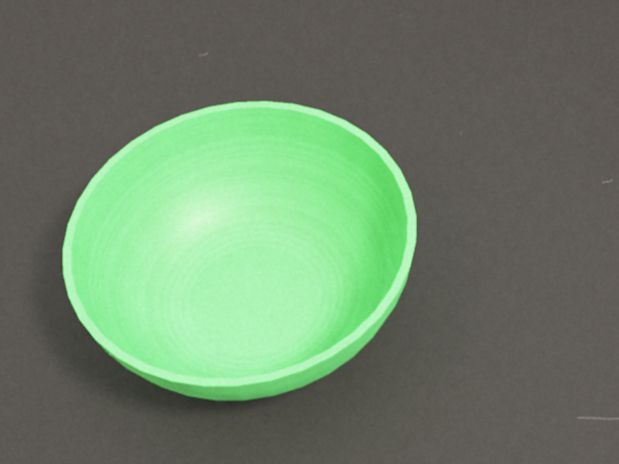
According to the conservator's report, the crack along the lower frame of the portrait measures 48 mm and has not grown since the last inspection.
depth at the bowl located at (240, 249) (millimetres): 532
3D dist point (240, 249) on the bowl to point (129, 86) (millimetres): 117
